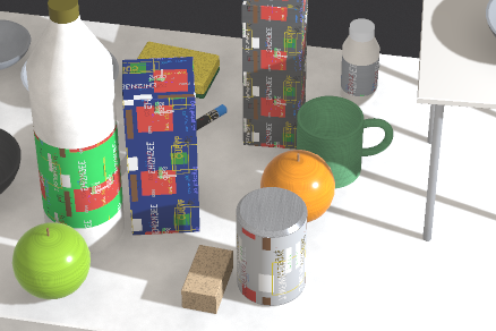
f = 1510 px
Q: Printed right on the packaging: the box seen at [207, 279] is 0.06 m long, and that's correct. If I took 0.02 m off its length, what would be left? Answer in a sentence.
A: That would be 0.04 m.
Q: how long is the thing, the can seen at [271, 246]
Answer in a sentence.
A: The span of the can seen at [271, 246] along its longest direction is 0.1 m.
